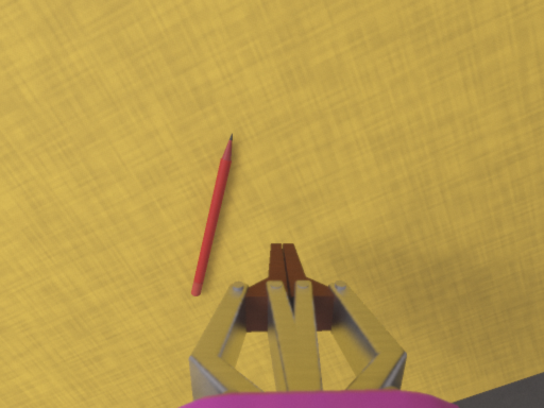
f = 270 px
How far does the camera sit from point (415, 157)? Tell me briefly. The depth at point (415, 157) is 19.4 centimetres.
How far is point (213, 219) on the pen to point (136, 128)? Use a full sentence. The 3D distance between point (213, 219) on the pen and point (136, 128) comes to 8.1 centimetres.
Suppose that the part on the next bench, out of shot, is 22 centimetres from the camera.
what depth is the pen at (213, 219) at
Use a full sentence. Seen from the camera, the pen at (213, 219) lies at a depth of 19.6 centimetres.
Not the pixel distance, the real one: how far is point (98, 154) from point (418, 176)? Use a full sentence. The segment joining point (98, 154) and point (418, 176) has a length of 22.7 centimetres.
